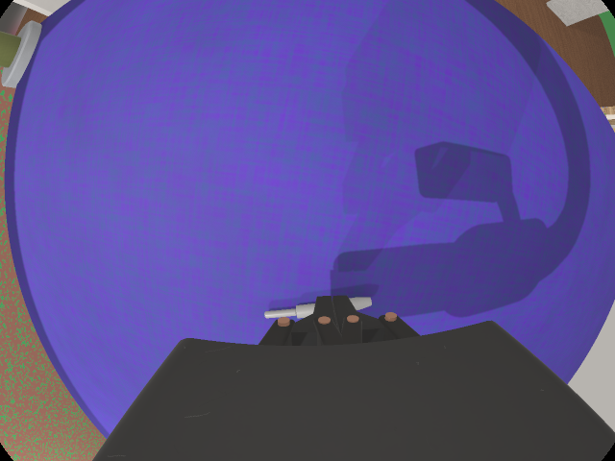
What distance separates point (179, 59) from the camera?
Around 3.6 inches.

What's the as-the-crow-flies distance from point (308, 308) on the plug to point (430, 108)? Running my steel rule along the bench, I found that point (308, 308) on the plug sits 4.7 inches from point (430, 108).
4.7 inches.

